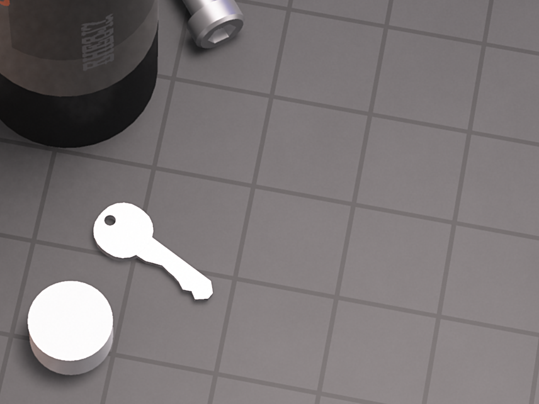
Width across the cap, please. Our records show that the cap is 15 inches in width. 15 inches can't be right. It looks like about 1 inch.
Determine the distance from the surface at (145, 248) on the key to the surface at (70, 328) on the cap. 1.6 inches
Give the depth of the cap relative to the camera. 34.2 inches
